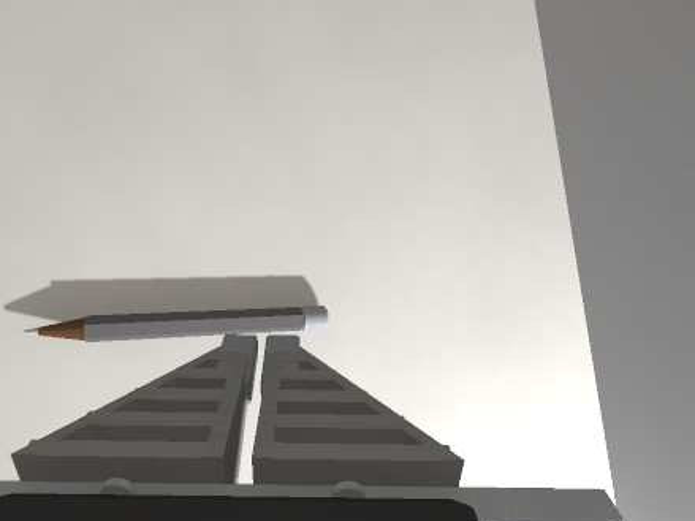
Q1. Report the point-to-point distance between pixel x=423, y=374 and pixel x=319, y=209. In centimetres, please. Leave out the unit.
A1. 9.5

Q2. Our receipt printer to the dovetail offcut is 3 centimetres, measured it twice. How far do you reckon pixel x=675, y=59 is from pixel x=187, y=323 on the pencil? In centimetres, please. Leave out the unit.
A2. 29.1

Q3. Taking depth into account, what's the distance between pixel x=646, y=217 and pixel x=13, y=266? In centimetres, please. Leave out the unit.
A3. 31

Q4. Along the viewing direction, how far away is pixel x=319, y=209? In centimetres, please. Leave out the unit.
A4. 20.5

